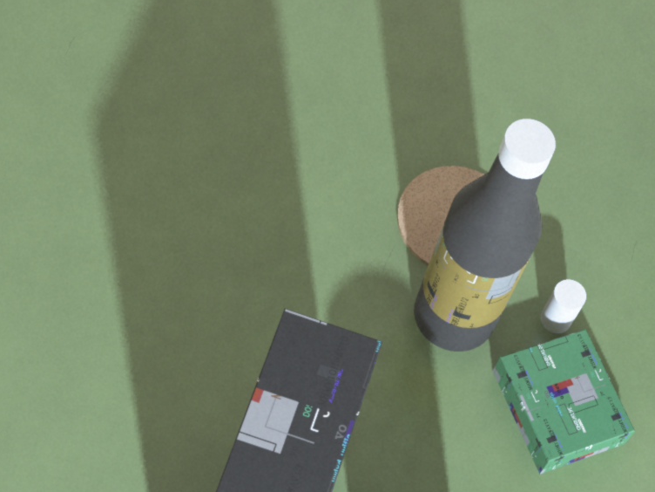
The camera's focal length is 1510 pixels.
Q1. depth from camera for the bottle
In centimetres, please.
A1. Roughly 93.2 cm from the viewpoint.

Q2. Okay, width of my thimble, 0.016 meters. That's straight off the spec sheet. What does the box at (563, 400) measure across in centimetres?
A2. The box at (563, 400): about 7.2 cm.

